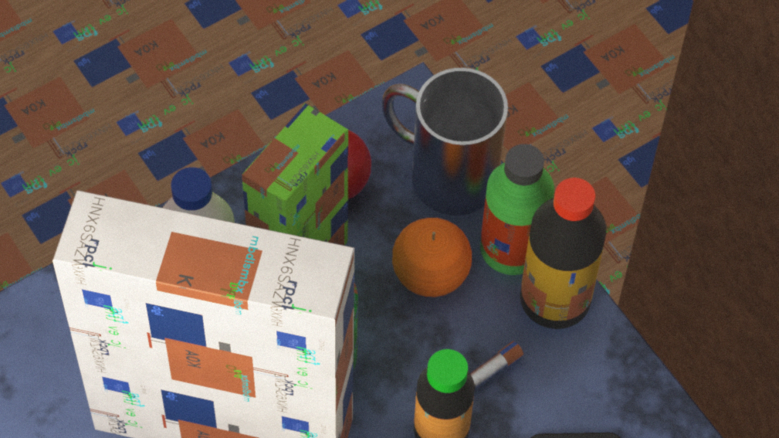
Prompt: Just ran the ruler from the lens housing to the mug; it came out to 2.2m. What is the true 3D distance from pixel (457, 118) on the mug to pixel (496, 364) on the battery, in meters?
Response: Straight line: 0.27m.

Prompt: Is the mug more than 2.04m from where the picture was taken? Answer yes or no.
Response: yes

